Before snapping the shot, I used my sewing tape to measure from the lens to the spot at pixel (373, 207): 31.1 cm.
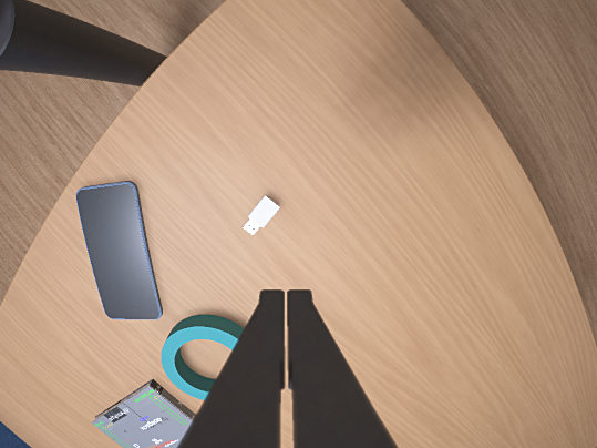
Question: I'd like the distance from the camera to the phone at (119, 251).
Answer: The camera is 31 cm from the phone at (119, 251).

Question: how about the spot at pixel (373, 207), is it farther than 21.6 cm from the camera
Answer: yes

